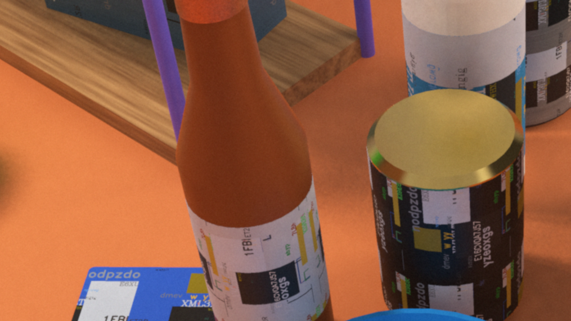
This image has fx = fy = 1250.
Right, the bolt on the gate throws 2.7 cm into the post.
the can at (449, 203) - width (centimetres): 7.2
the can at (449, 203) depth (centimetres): 57.6
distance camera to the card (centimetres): 69.7
